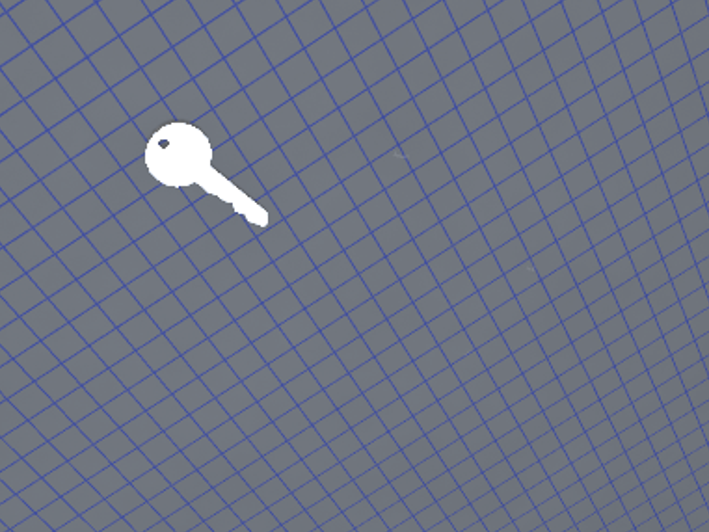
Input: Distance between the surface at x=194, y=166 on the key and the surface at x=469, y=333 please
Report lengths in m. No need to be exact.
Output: 0.15
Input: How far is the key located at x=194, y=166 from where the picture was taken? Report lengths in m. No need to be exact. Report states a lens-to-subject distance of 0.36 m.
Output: 0.36
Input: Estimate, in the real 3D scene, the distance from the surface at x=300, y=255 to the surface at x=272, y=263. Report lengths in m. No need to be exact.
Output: 0.01
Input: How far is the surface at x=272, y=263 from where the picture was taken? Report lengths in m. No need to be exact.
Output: 0.39
